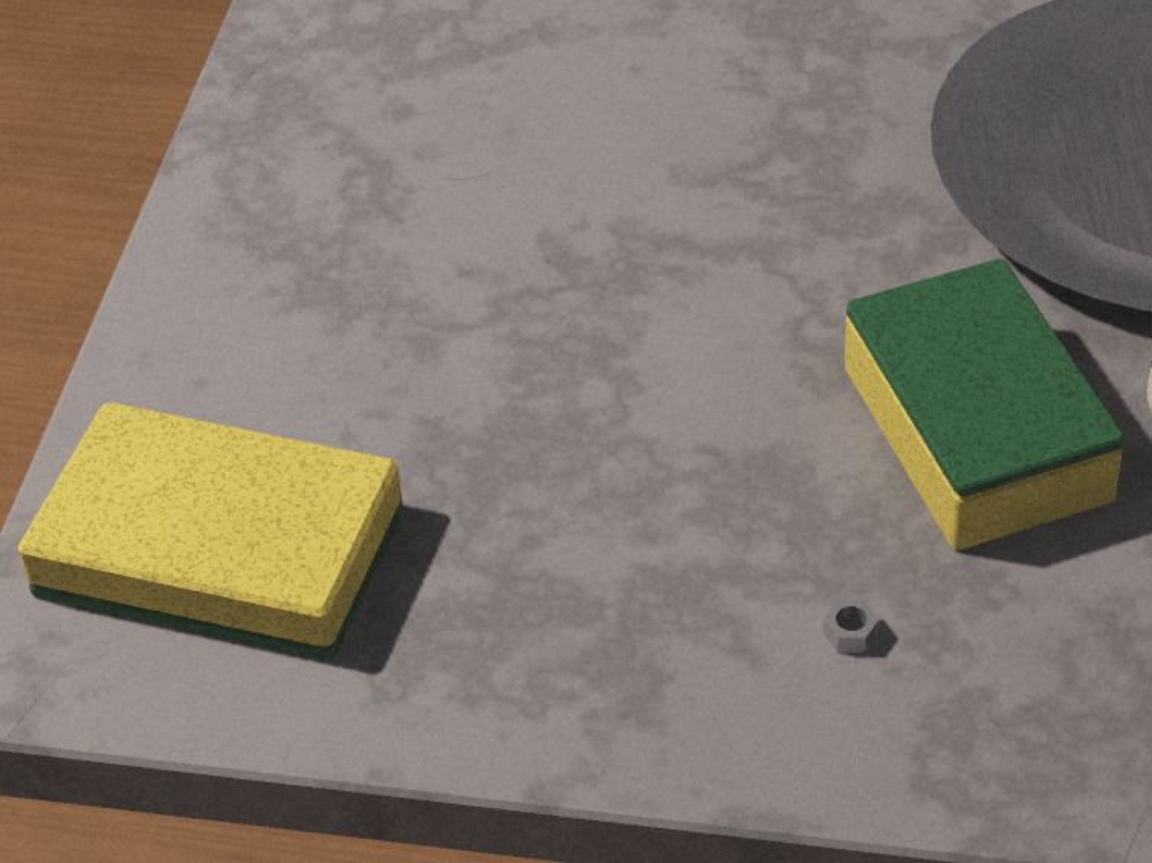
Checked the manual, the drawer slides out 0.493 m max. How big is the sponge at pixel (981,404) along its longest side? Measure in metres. 0.103
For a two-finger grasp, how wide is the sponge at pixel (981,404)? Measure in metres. 0.07
